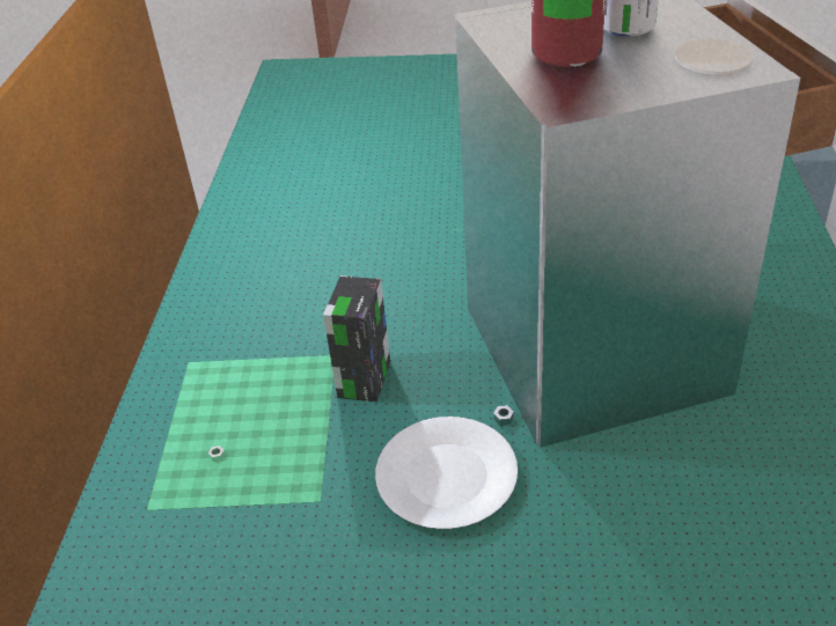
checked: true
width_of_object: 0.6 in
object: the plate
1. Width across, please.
Roughly 0.6 feet. The 0.6 in figure must have the wrong number or unit.
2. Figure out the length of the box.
Roughly 0.6 feet at its longest.
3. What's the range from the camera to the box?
Its depth is about 4.4 feet.
